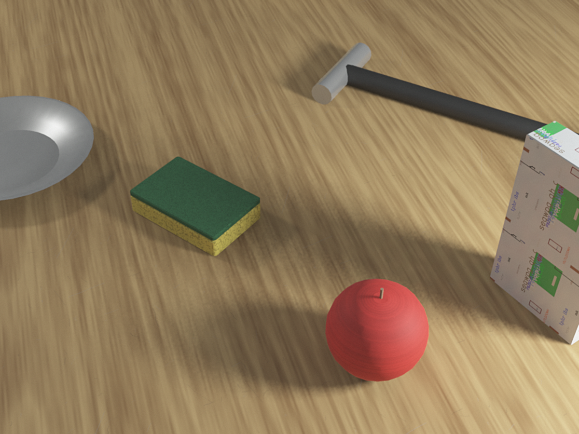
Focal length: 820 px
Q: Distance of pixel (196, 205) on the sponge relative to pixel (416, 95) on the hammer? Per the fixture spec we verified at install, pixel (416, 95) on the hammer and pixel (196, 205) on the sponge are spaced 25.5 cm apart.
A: 25.5 cm.
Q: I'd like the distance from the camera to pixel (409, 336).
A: 51.7 cm.
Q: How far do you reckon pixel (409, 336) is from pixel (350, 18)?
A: 49.8 cm.
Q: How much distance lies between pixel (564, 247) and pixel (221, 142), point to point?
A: 32.9 cm.
